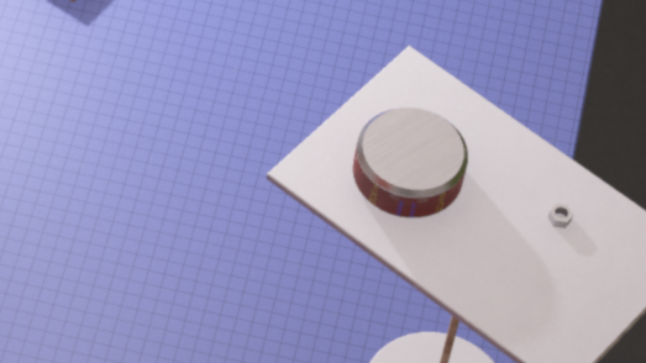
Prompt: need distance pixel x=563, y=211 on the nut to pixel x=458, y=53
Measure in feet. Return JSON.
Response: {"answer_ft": 1.5}

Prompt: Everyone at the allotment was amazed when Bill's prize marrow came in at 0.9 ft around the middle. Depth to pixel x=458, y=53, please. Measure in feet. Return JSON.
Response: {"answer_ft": 8.2}

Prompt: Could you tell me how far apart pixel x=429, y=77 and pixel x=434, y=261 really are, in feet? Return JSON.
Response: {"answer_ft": 0.6}

